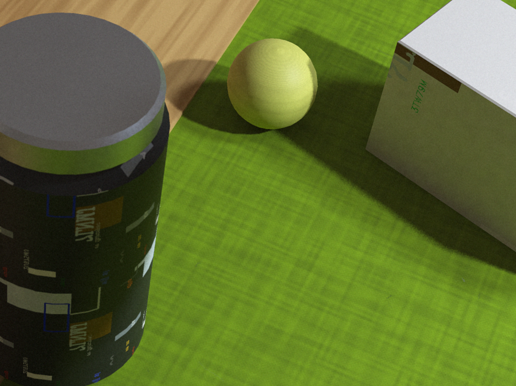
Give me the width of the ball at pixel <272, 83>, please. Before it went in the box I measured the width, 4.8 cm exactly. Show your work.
Physical size ≈ 4.8 cm (your figure)
So the width is 4.8 cm.
